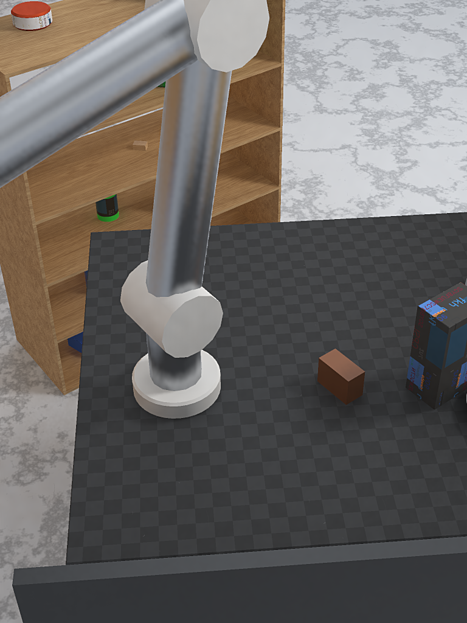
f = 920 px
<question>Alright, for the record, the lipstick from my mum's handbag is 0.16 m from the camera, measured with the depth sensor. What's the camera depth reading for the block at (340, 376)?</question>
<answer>Approx. 1.447 m.</answer>
